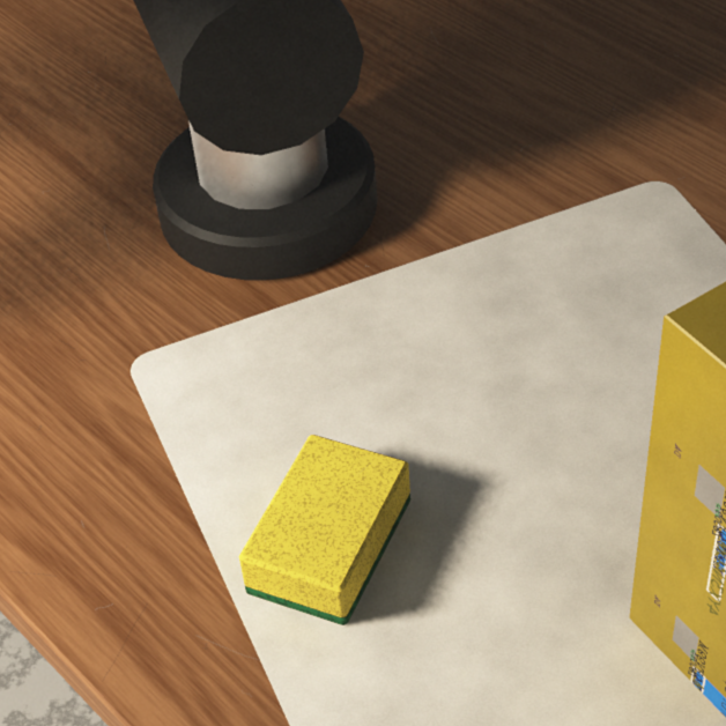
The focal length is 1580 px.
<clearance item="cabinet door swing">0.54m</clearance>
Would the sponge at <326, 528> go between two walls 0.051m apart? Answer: no
